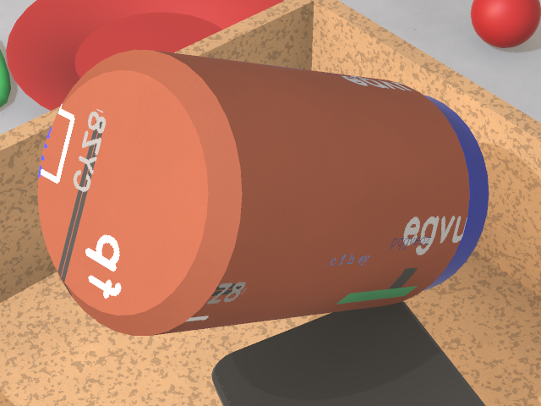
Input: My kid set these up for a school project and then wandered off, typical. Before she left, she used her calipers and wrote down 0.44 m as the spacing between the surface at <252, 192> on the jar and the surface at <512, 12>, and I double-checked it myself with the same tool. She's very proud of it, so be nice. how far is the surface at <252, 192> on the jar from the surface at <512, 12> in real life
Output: 0.44 m
